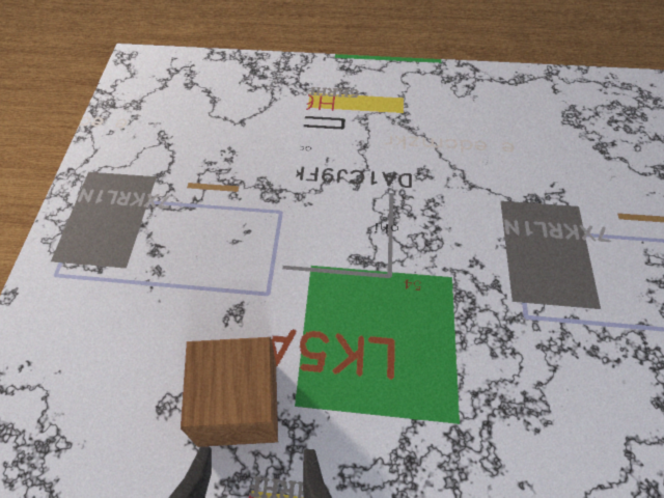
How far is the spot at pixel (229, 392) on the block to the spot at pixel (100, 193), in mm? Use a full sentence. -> From the spot at pixel (229, 392) on the block to the spot at pixel (100, 193) it is 219 millimeters.
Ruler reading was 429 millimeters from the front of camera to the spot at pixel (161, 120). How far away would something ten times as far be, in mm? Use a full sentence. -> It works out to 4290 millimeters.
